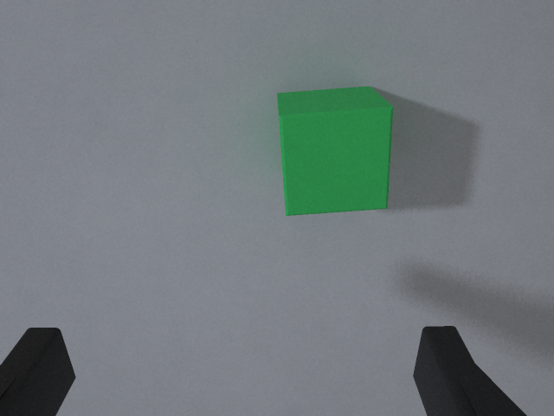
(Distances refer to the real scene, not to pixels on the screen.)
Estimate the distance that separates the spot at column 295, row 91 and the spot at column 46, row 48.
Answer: Approximately 0.107 m
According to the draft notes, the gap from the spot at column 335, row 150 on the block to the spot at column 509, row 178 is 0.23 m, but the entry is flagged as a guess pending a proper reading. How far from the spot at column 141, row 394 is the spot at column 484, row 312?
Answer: Approximately 0.221 m
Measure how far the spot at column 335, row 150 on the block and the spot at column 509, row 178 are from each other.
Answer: Approximately 0.107 m
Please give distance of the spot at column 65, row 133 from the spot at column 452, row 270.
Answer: Approximately 0.211 m
